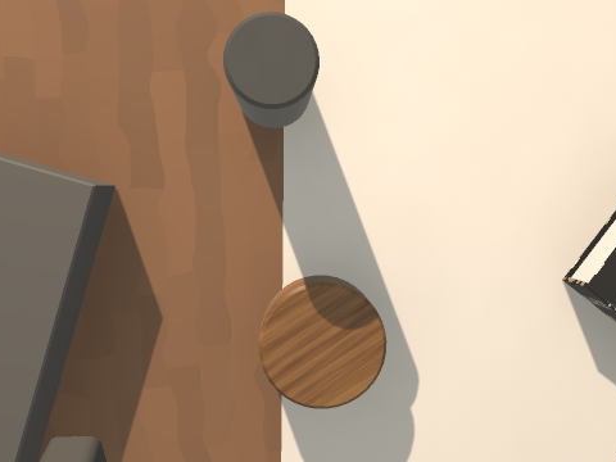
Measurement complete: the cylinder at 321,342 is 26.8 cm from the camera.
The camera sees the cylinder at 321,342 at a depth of 26.8 cm.
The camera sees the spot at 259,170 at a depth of 28.9 cm.
